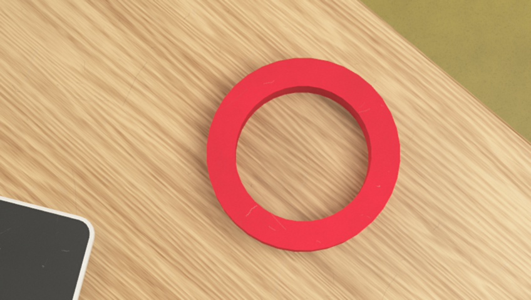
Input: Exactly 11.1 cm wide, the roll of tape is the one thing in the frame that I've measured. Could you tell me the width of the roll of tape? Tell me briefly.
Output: 11.1 cm
